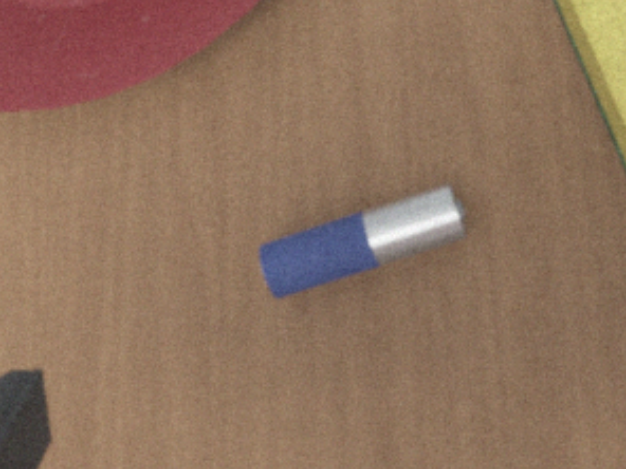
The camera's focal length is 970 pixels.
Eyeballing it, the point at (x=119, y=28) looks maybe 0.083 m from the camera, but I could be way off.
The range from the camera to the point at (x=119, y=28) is 0.269 m.
